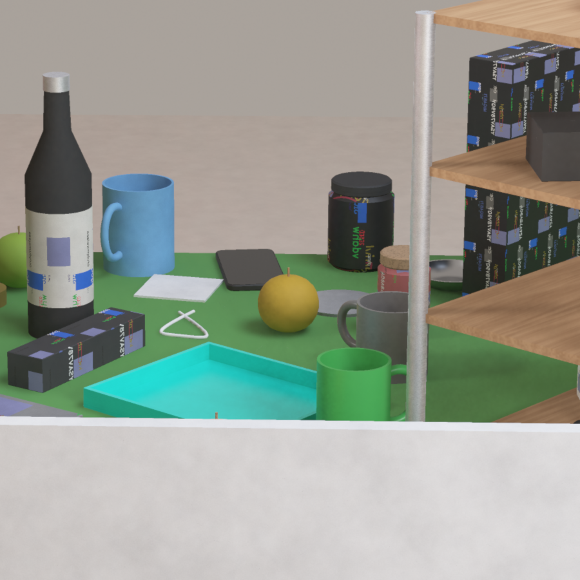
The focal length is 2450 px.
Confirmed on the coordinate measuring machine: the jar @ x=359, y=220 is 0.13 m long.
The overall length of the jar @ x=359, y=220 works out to 0.13 m.
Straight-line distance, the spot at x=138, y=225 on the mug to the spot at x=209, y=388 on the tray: 0.44 m.
